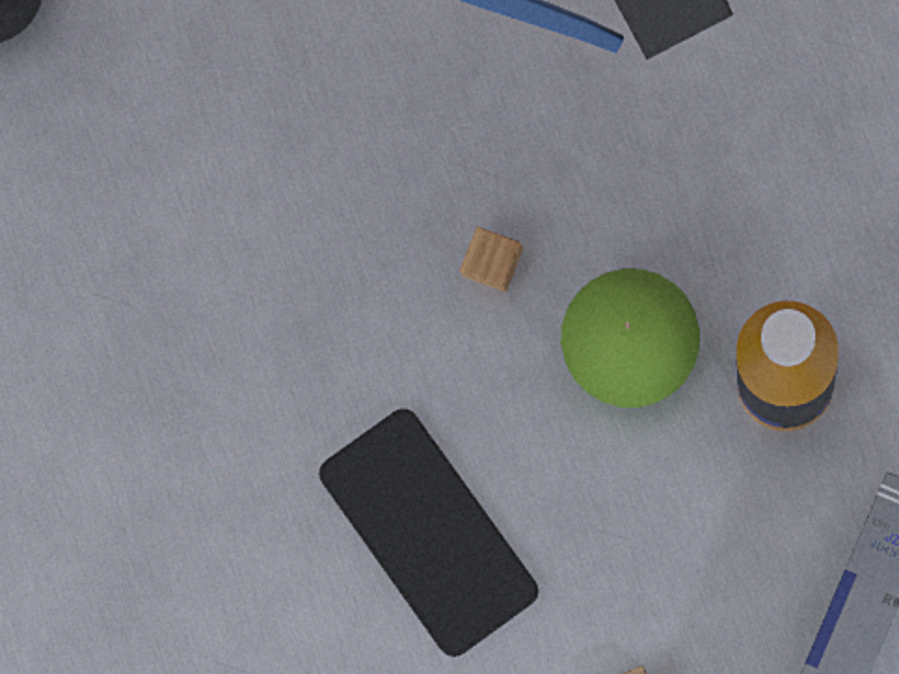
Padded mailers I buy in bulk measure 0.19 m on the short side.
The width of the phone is 0.07 m.
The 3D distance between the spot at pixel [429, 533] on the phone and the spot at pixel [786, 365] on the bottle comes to 0.27 m.
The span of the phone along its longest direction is 0.14 m.
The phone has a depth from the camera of 1.94 m.
